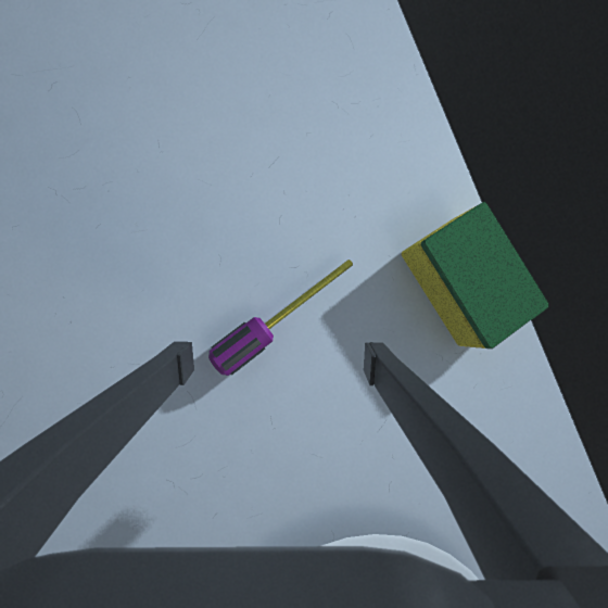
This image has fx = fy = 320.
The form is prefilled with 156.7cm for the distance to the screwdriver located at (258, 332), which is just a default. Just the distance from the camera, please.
21.3cm
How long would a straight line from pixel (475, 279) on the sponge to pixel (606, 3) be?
45.8cm
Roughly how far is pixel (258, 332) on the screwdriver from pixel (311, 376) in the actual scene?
5.6cm
